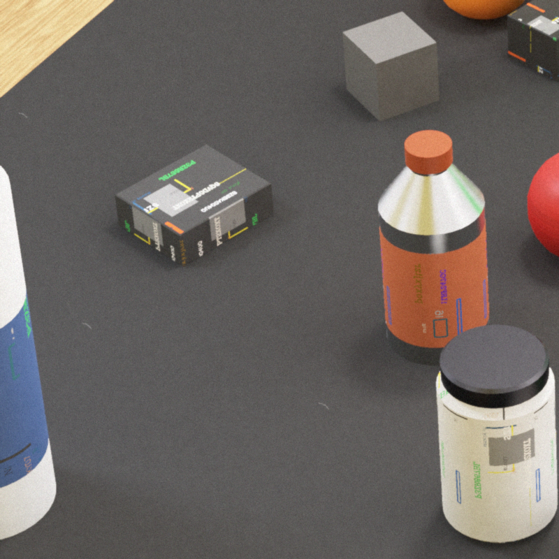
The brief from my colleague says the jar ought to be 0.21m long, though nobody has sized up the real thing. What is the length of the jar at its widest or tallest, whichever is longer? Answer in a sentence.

The overall length of the jar works out to 0.13m.

